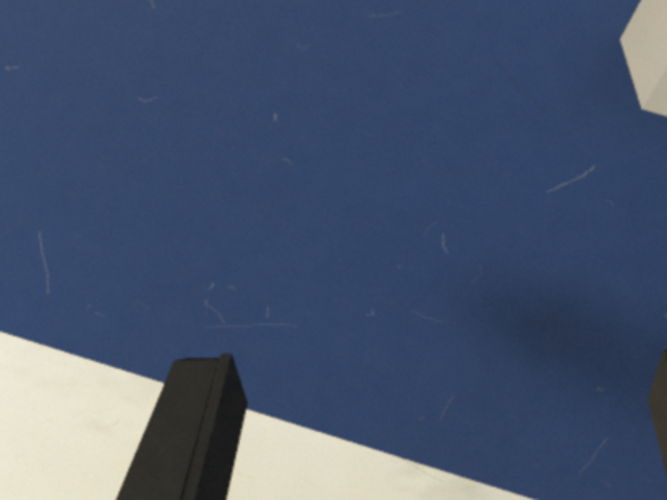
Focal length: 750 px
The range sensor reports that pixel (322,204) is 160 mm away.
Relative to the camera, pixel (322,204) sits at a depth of 160 mm.
